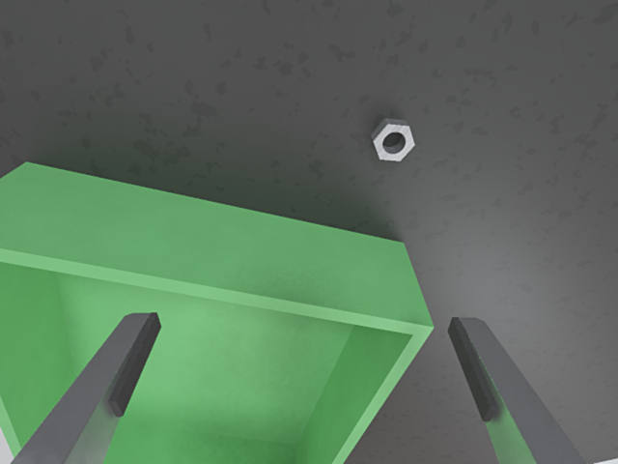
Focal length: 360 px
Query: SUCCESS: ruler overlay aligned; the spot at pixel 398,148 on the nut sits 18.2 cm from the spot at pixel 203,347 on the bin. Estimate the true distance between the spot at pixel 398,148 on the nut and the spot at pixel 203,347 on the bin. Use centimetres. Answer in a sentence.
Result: The direct distance between the spot at pixel 398,148 on the nut and the spot at pixel 203,347 on the bin works out to 18.2 cm.
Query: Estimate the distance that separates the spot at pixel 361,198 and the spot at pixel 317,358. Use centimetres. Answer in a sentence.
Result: The straight-line distance between the spot at pixel 361,198 and the spot at pixel 317,358 is 12.8 cm.
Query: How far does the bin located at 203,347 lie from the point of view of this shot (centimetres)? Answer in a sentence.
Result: Measured from the camera, the bin located at 203,347 is 24.8 cm away.
